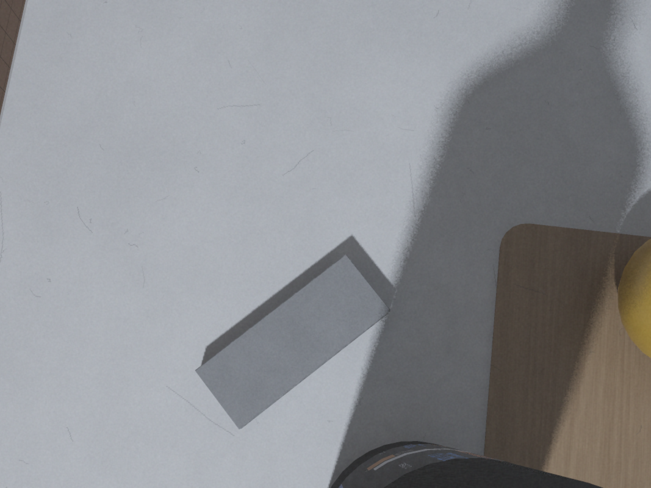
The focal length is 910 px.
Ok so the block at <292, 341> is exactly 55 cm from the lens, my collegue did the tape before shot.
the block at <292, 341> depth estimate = 55 cm
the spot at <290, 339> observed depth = 55 cm
